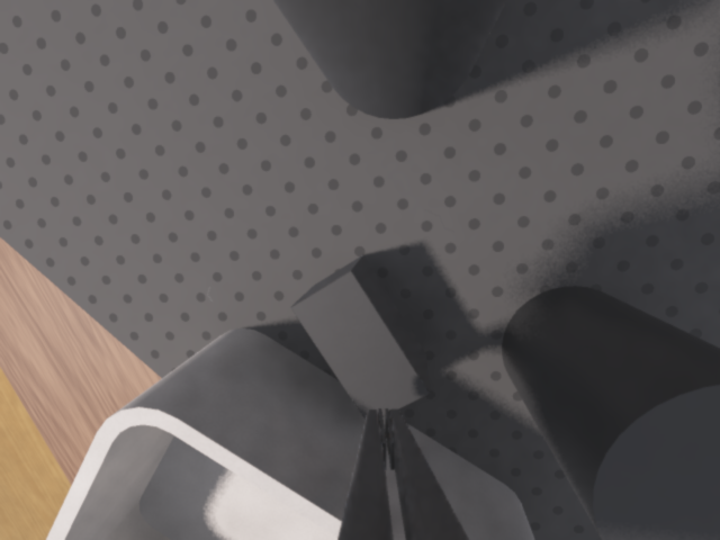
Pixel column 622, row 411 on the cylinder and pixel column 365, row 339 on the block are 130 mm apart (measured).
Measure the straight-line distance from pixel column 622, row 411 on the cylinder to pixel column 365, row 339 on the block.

130 mm.

